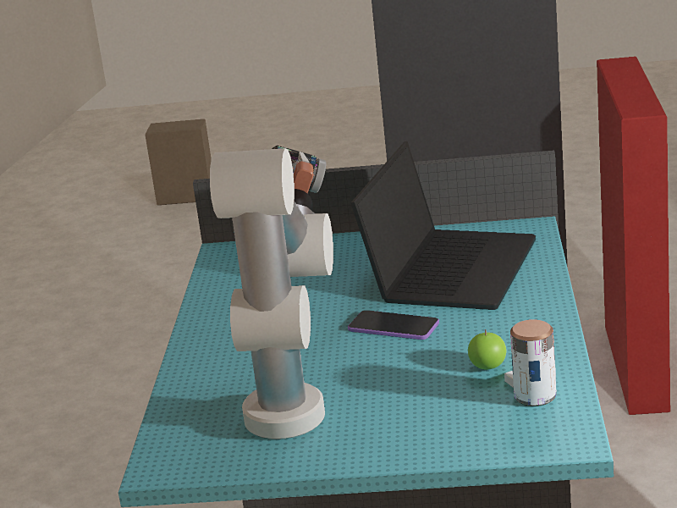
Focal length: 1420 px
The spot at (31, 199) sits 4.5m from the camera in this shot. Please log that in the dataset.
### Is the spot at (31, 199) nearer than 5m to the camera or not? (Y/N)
Y.

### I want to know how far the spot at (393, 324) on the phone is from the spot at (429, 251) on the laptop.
0.2m.

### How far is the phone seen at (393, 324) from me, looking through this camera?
1.9m.

